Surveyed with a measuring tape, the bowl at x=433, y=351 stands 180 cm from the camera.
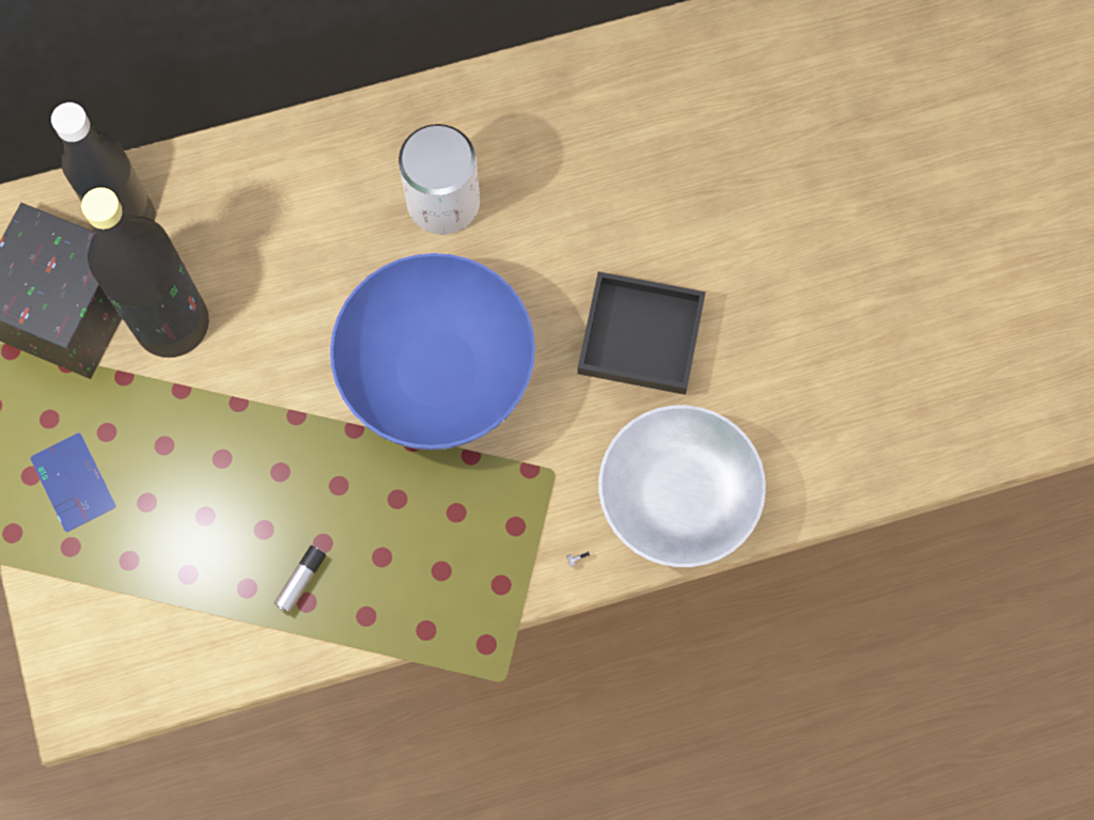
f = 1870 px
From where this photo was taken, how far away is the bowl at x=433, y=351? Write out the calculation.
Depth = 180.0 cm (given)
So the depth is 180.0 cm.
